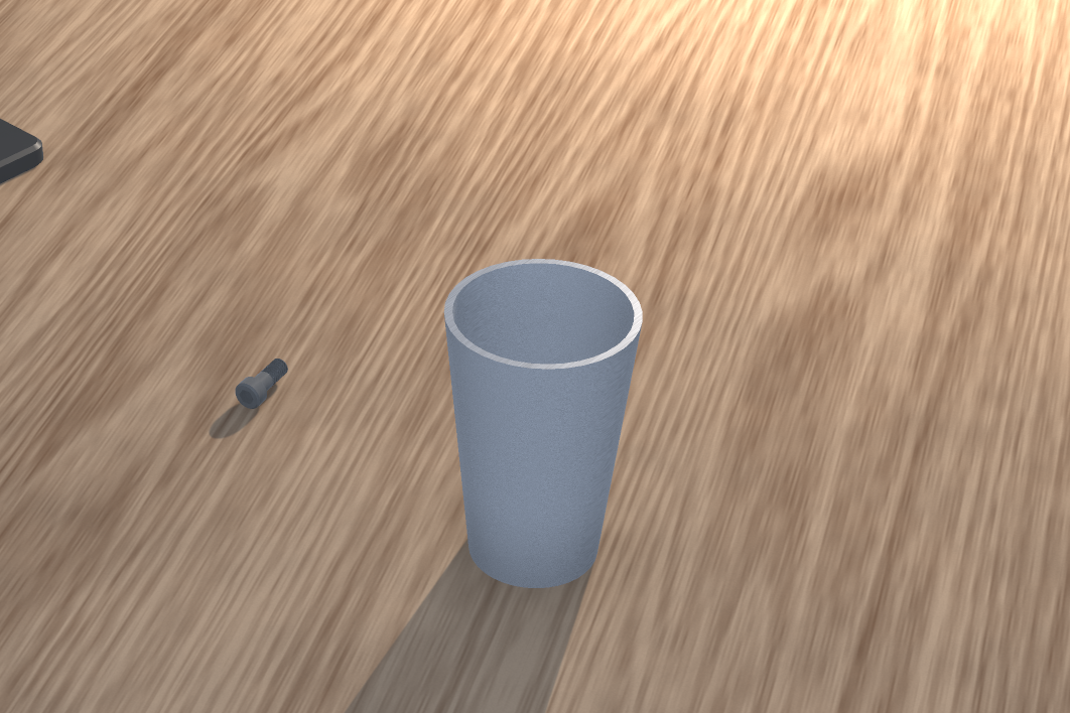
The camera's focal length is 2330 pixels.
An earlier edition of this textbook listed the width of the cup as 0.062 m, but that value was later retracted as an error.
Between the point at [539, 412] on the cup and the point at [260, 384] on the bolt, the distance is 0.182 m.
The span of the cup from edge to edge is 0.061 m.
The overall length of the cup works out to 0.122 m.
